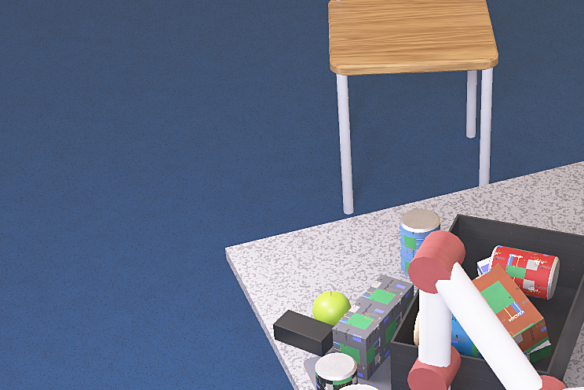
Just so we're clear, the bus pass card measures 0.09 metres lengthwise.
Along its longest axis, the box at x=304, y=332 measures 0.11 metres.
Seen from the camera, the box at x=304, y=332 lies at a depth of 2.27 metres.
